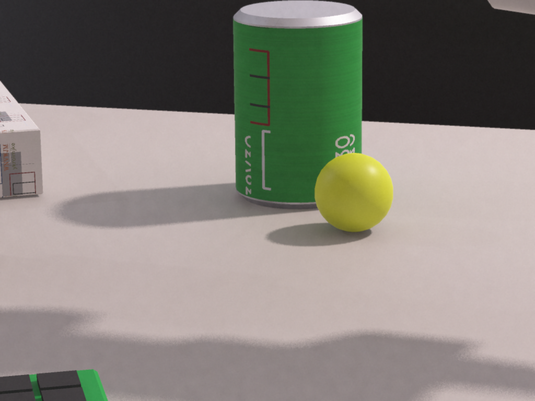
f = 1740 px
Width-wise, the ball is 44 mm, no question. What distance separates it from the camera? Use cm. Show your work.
Physical size = 4.4 cm, as given
Opposite edges: (314, 192), (392, 192)
Size in the image = 392 - 314 = 78 px
Distance from the camera = focal length * physical size / size in the image = 1740 * 4.4 / 78 = 98.2 cm
